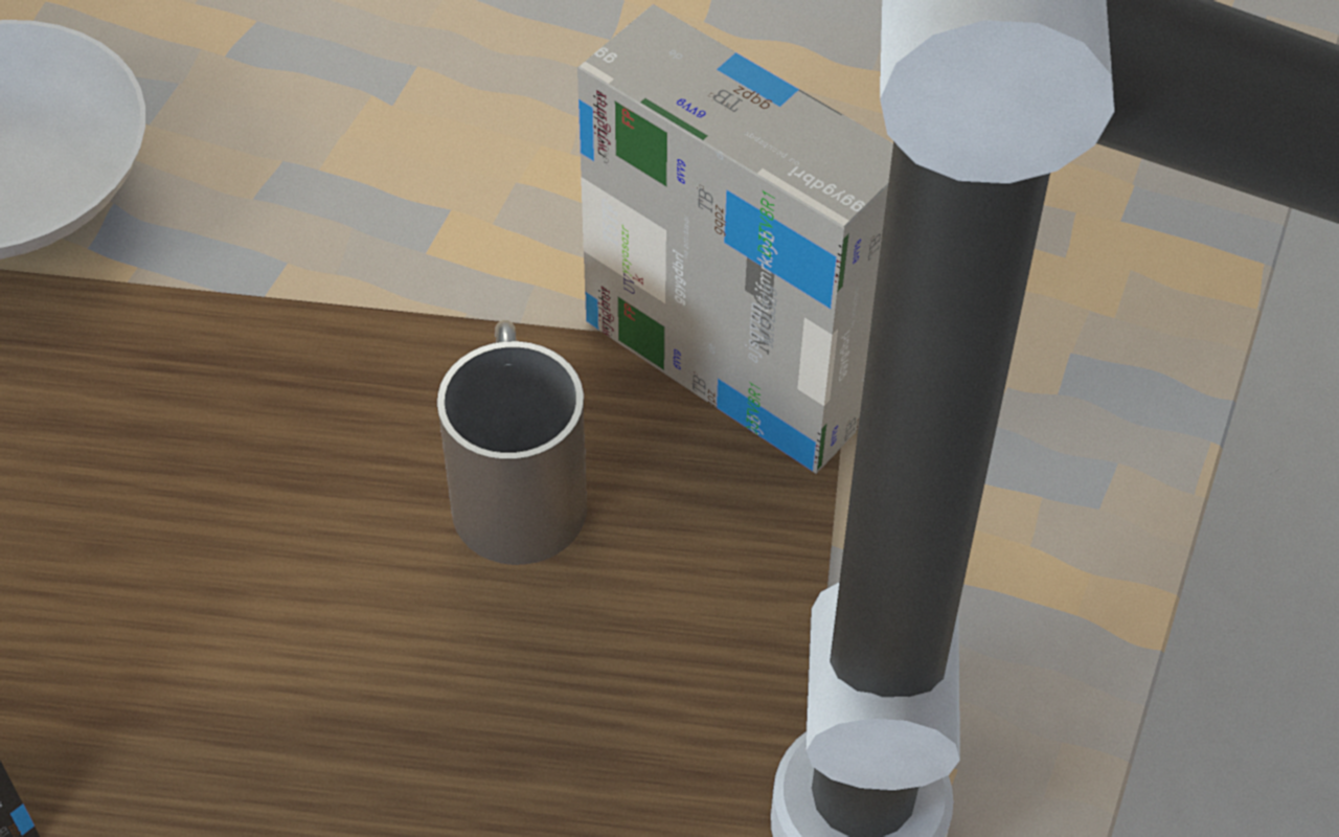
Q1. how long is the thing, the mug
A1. 4.7 in

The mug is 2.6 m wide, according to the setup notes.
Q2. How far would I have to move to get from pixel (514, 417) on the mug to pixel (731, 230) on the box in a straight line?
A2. 6.1 in

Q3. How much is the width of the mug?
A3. It looks closer to 2.6 in, so I'd double-check that 2.6 m.

